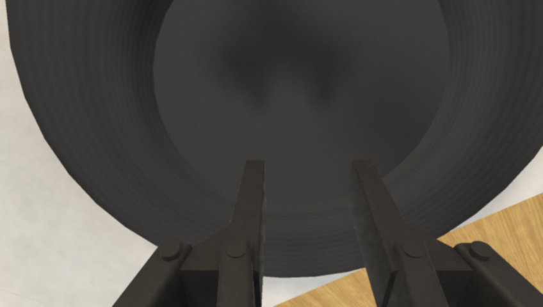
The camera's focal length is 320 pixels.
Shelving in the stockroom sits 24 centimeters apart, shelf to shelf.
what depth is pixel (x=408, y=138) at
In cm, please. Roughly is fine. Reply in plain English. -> Estimated at 15 centimeters.
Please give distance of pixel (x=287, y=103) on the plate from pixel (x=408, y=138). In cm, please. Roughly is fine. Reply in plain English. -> Around 6 centimeters, point to point.
